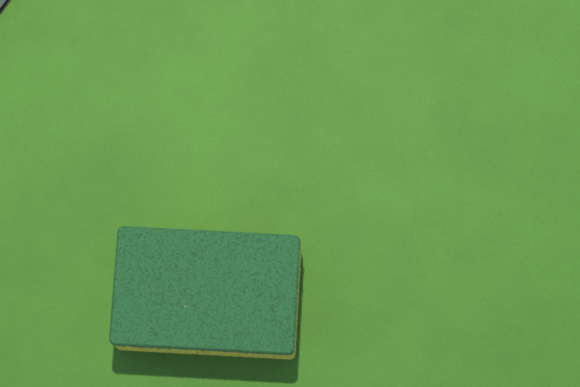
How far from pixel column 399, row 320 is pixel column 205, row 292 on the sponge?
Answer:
Straight line: 4 in.
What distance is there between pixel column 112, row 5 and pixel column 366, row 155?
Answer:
It comes to 6 in.
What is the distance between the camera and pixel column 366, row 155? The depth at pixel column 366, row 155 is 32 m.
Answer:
Roughly 32 in. The 32 m figure must have the wrong number or unit.
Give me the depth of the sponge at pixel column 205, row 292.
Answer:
31 in or so.
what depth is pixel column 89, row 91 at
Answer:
Pixel column 89, row 91 sits about 33 in away.
